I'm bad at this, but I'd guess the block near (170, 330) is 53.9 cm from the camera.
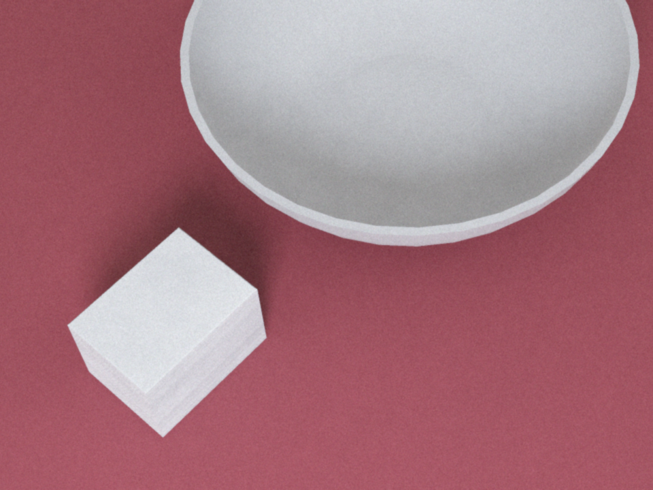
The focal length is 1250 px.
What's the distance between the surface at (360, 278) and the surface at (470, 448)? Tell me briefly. Somewhere around 7.4 cm.
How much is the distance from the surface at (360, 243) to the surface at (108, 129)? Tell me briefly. Looks like 11 cm.
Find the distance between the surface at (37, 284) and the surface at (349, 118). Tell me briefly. Close to 13 cm.
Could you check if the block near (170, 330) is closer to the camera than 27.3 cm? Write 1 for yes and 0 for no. 0
